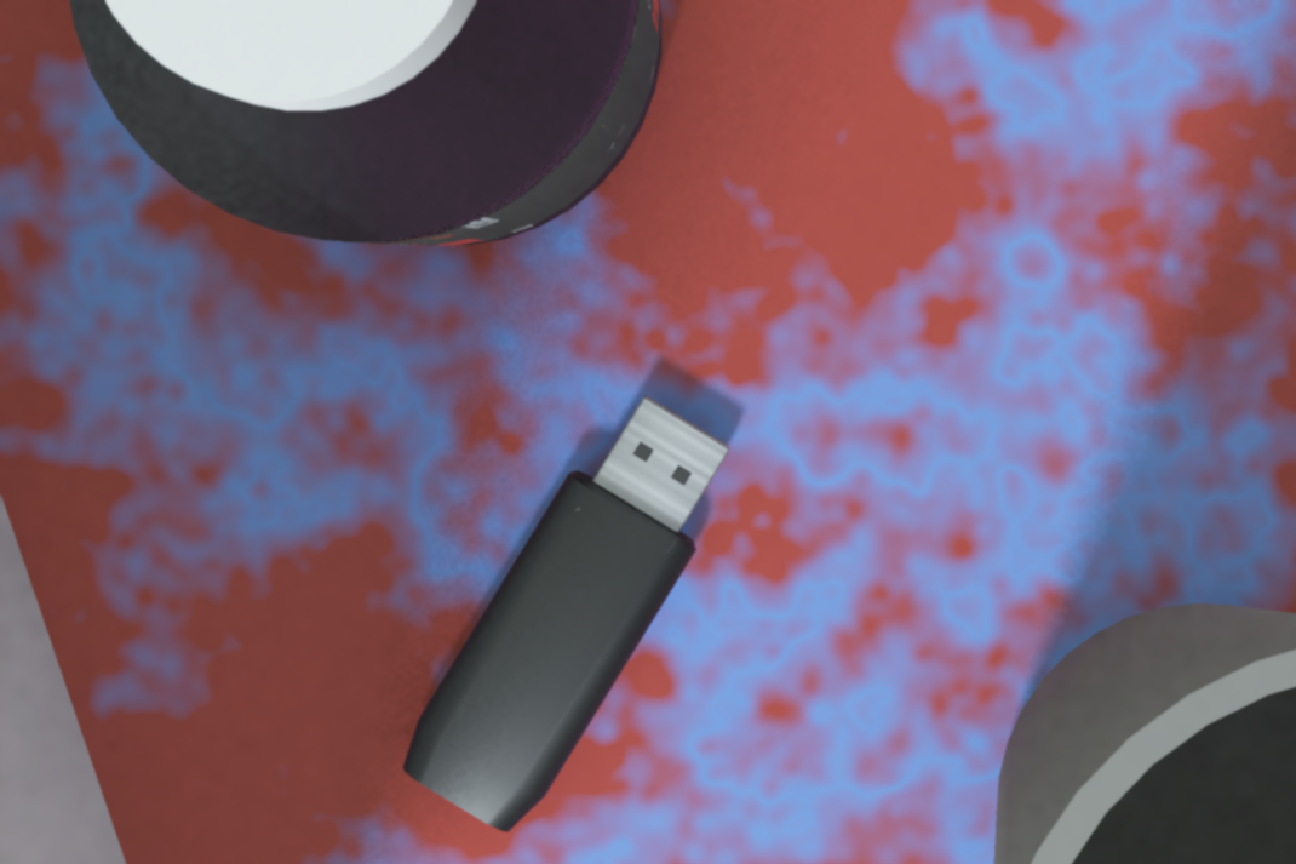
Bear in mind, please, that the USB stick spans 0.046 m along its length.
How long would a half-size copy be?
0.023 m
